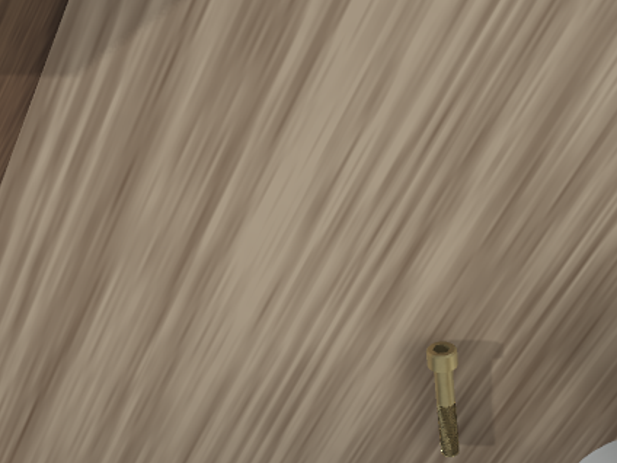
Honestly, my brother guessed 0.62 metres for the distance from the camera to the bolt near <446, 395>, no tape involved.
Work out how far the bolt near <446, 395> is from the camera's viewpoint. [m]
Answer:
about 0.213 metres
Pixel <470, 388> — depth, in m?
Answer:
about 0.219 metres
